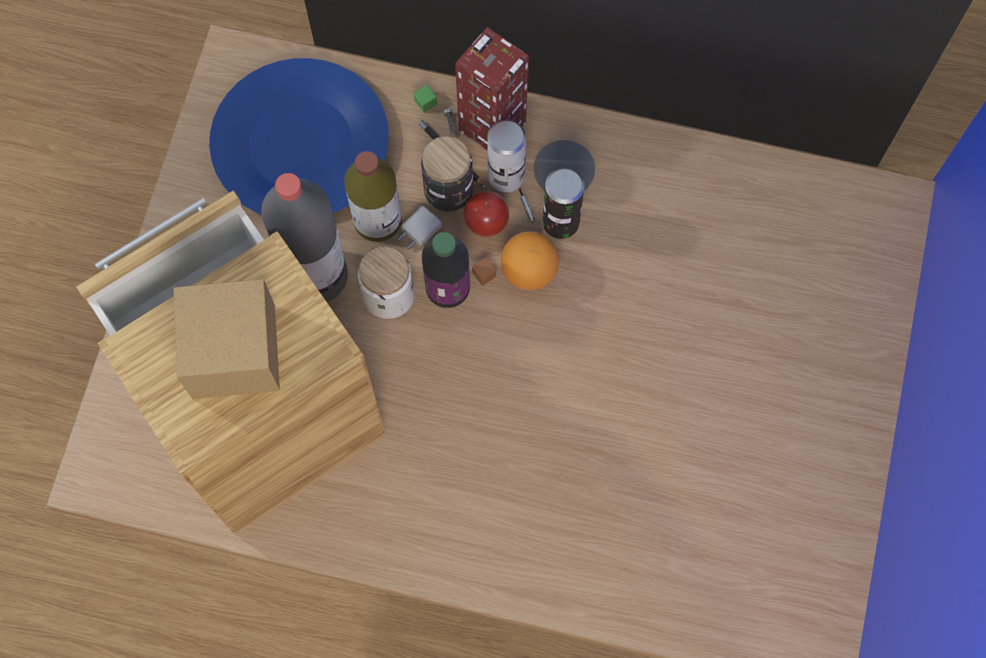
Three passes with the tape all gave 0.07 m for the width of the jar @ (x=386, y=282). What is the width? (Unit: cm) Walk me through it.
Real size ~ 7.0 cm (from the question)
Answer: 7.0 cm
